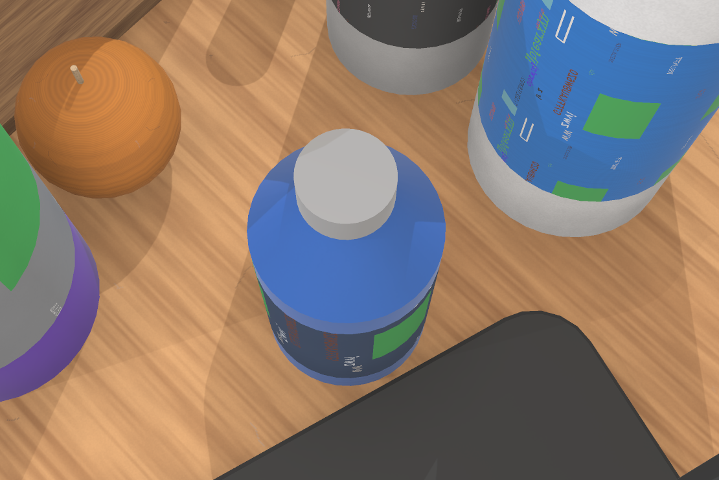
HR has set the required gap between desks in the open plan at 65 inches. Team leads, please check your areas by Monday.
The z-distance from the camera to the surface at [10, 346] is 14 inches.
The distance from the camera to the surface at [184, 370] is 16 inches.
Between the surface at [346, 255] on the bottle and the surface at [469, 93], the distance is 7 inches.
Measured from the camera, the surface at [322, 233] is 12 inches away.
